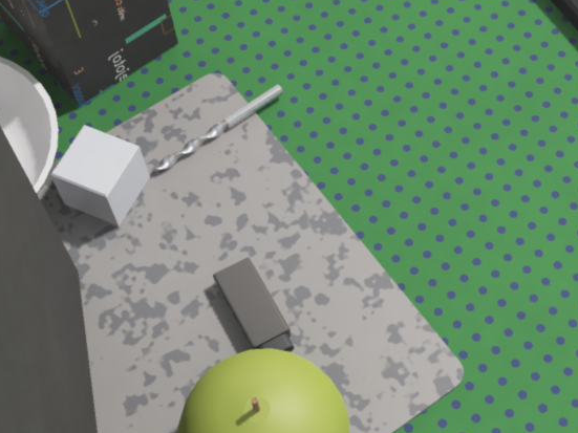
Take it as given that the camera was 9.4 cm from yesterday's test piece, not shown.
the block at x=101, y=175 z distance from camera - 54 cm
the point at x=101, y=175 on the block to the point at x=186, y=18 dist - 12.5 cm
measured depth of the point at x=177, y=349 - 52.8 cm
